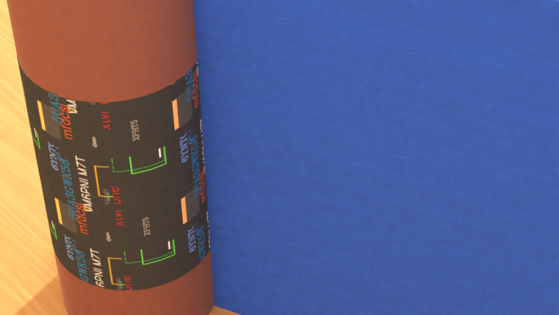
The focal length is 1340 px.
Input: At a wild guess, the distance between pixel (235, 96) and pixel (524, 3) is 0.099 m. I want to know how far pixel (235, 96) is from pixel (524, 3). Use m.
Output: 0.136 m
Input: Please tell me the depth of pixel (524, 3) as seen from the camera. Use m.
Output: 0.448 m
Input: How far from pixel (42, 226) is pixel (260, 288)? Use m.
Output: 0.13 m
